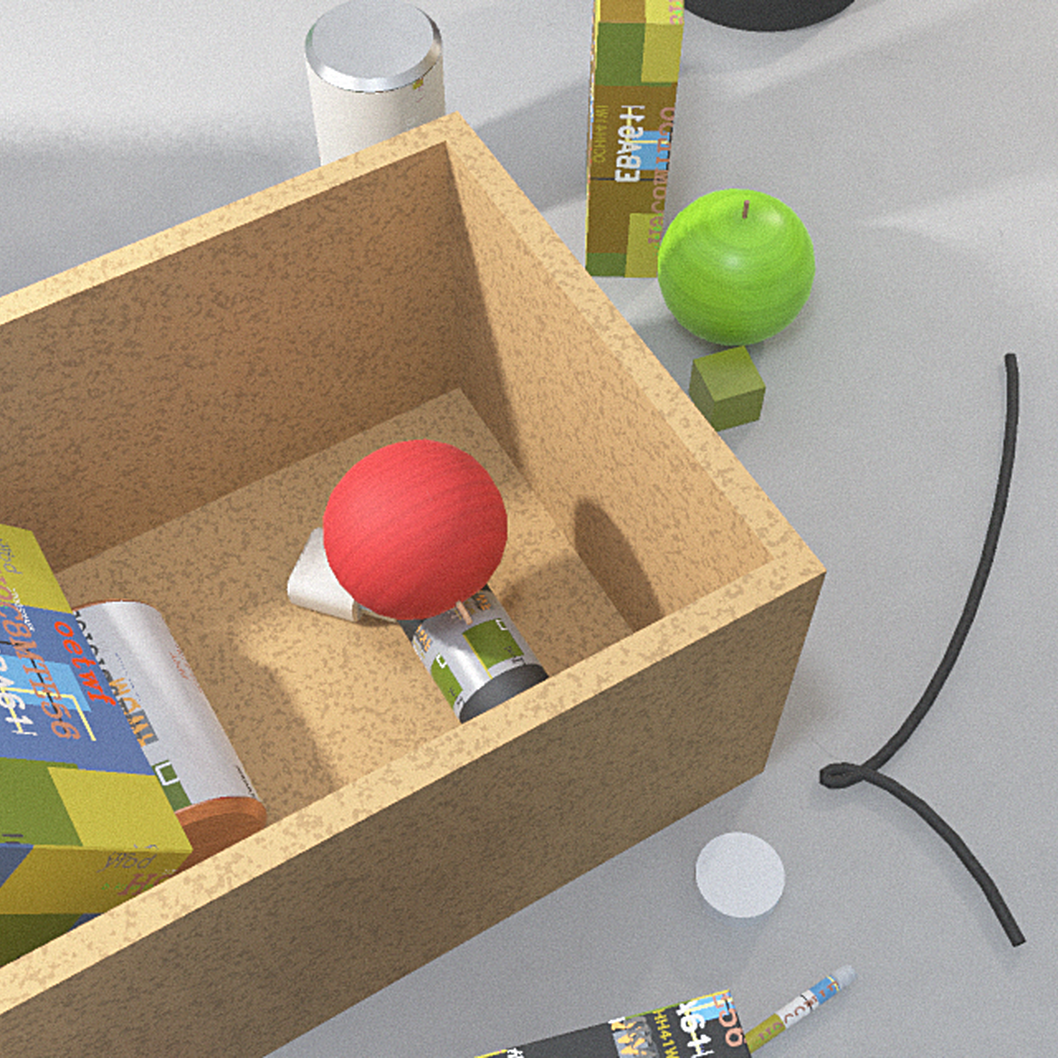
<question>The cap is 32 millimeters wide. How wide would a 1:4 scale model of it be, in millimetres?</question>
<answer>8</answer>
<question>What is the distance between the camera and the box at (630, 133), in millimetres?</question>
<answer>676</answer>
